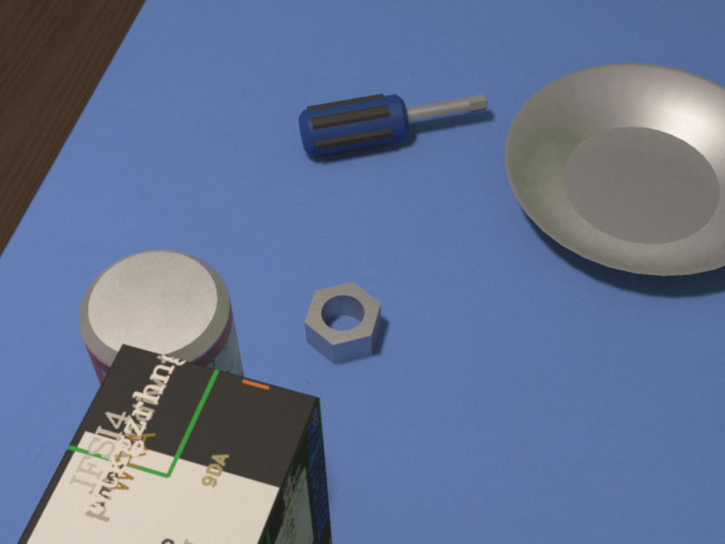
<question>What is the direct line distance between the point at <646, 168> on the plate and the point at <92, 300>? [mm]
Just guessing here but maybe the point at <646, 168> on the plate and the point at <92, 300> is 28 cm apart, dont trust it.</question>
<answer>approx. 325 mm</answer>
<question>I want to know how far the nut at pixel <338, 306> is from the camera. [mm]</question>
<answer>approx. 563 mm</answer>
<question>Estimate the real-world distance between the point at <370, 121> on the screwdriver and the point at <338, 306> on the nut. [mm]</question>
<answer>approx. 110 mm</answer>
